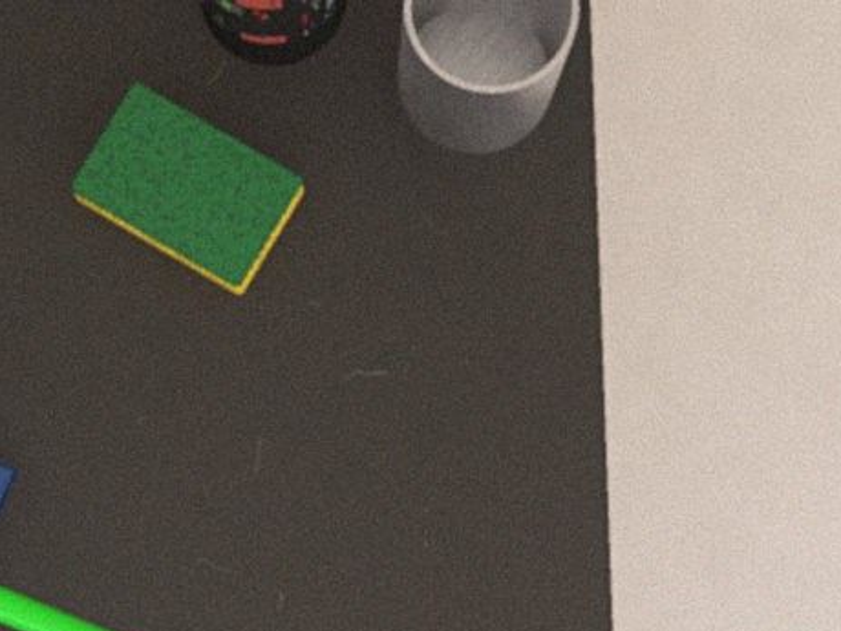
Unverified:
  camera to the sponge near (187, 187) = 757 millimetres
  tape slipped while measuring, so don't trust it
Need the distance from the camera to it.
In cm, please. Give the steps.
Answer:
Actual span ~ 10.1 cm
Edges: (101, 136), (274, 238)
Span in pixels = sqrt((274 - 101)**2 + (238 - 136)**2) = 201 px
Focal length ~ 2030 px
Depth = focal length * actual span / span in pixels = 2030 * 10.1 / 201 = 102.0 cm
